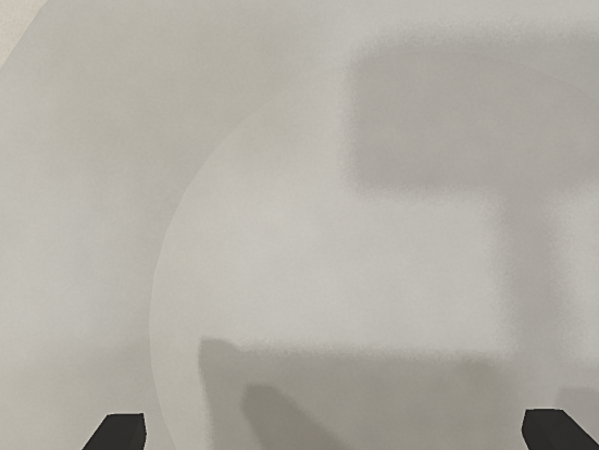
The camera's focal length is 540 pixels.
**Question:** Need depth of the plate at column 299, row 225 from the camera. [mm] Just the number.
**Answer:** 144

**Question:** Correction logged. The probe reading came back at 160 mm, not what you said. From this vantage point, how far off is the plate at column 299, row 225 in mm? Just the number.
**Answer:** 160

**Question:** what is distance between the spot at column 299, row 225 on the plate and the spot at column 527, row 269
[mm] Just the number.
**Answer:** 66

